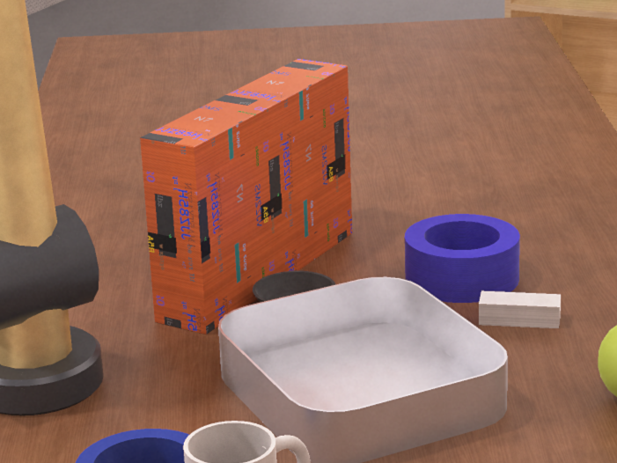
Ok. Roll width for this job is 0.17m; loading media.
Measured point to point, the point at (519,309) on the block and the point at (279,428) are 0.3m apart.
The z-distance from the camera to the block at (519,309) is 1.54m.
